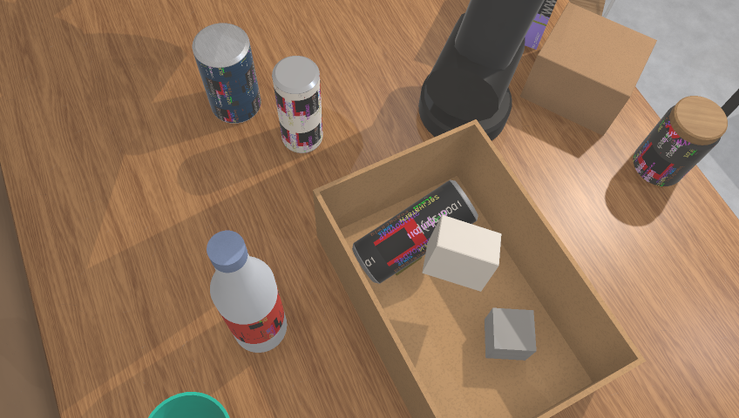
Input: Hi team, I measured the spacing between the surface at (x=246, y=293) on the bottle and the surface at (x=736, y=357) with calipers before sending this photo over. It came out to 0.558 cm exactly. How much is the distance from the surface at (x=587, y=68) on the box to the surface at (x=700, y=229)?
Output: ~0.245 metres
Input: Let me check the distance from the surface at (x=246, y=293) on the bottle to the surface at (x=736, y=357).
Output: About 0.558 metres, going by the photo. Is 0.558 cm a typo?
